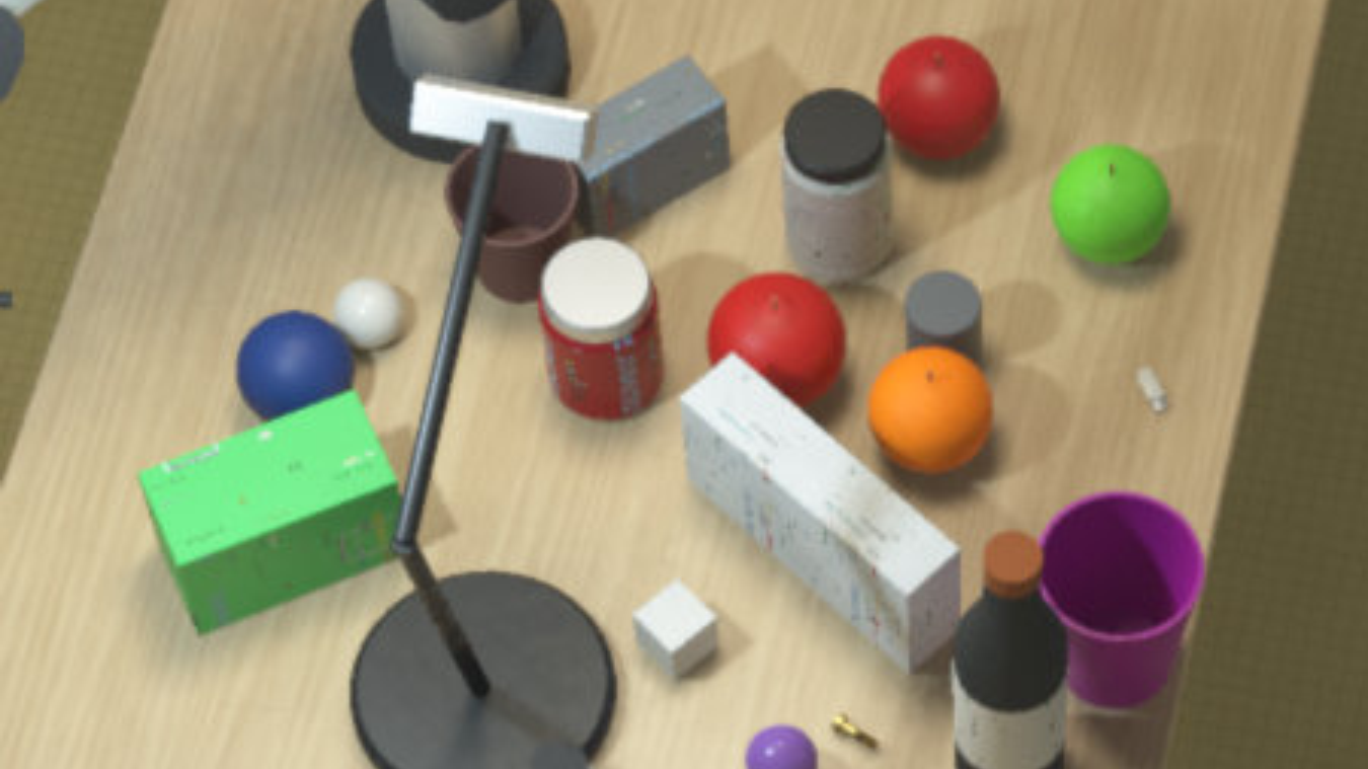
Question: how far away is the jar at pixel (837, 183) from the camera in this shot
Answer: 9.1 ft.

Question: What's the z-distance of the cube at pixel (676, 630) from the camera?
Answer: 9 ft.

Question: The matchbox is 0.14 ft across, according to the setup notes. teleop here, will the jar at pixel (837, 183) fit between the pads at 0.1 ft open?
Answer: No.

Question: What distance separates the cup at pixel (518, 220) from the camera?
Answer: 9.4 ft.

